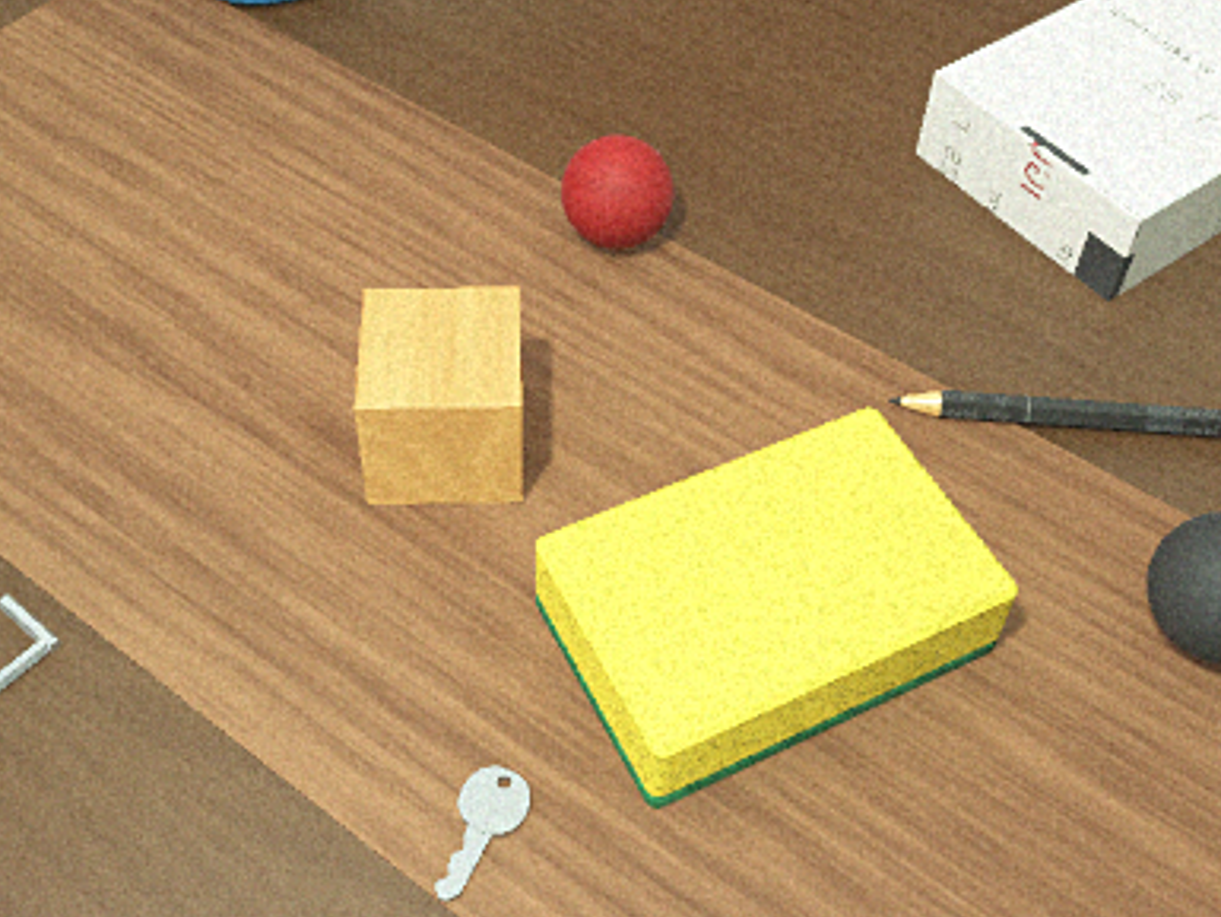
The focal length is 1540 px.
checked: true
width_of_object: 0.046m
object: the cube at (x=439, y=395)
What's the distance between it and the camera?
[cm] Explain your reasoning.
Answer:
Actual size = 4.6 cm (as stated)
Opposite edges: (356, 396), (518, 396)
Apparent size = 518 − 356 = 162 px
Distance = focal length × actual size / apparent size = 1540 × 4.6 / 162 = 43.7 cm
